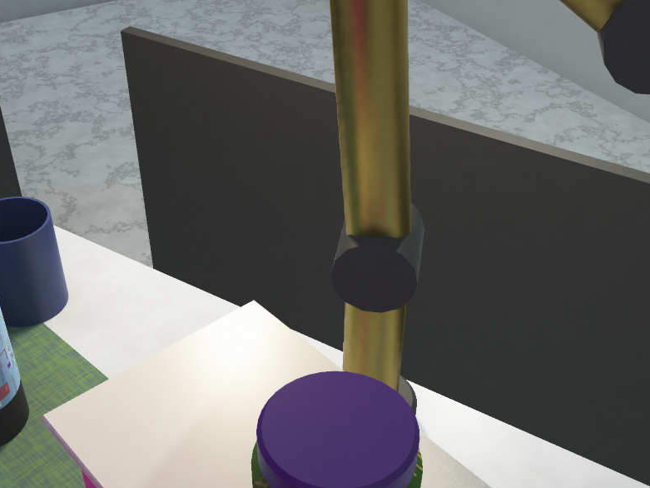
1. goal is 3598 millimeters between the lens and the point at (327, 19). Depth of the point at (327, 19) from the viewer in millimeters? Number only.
3547
